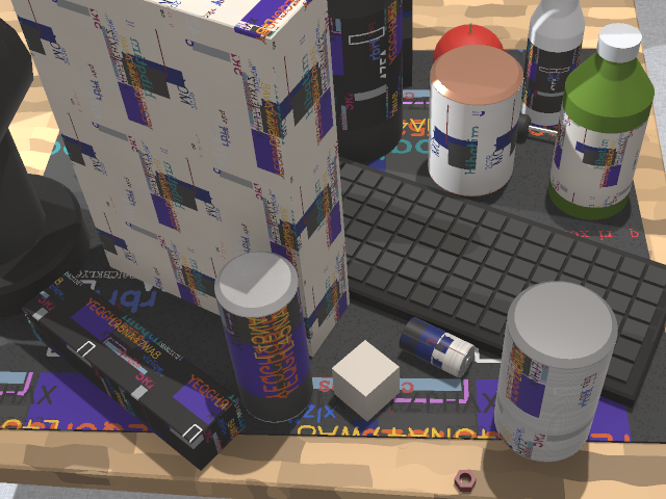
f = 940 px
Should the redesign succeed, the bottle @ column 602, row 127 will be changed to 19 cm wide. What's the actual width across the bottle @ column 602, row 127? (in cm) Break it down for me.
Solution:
Distance from the camera ≈ 72.3 cm
Edges: (561, 110), (644, 131)
Size in the image = √((644 − 561)² + (131 − 110)²) = 86 px
Real size = distance from the camera × size in the image ÷ focal length = 72.3 × 86 ÷ 940 = 6.6 cm
